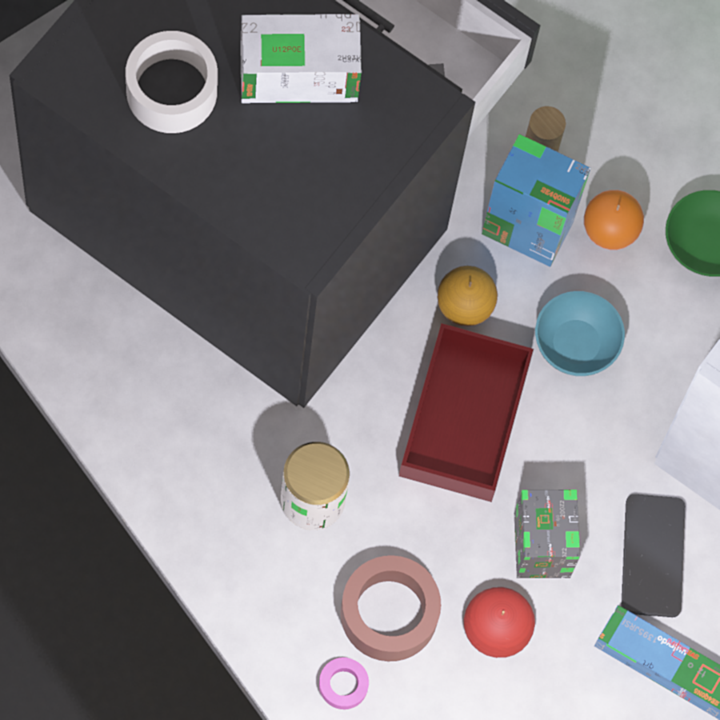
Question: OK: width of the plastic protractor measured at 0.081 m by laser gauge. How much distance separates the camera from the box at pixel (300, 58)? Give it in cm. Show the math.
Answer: Real size ≈ 12.5 cm
Opposite edges: (241, 58), (360, 58)
Apparent size = 360 - 241 = 119 px
Focal length ≈ 3080 px
Depth = focal length · real size / apparent size = 3080 · 12.5 / 119 = 323.5 cm
